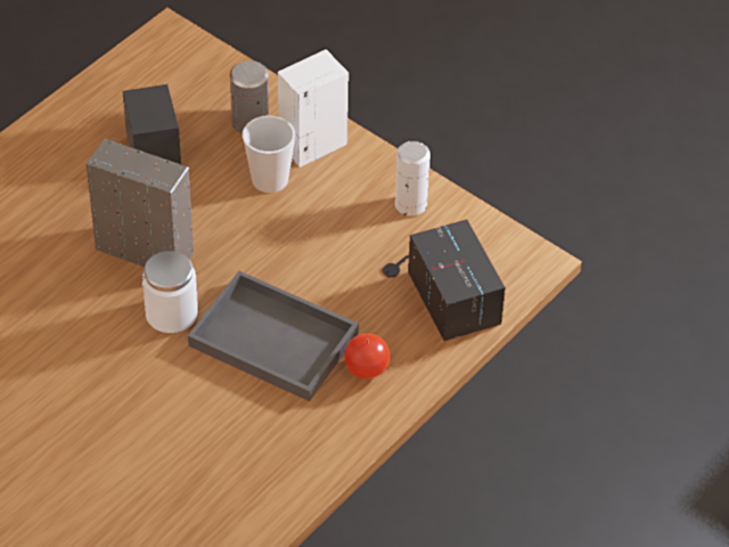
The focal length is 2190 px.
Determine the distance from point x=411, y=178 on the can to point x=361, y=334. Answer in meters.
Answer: roughly 0.31m
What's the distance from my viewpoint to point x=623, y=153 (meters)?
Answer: Roughly 5.09m.
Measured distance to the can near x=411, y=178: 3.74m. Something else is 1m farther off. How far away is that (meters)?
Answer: That comes to 4.74m.
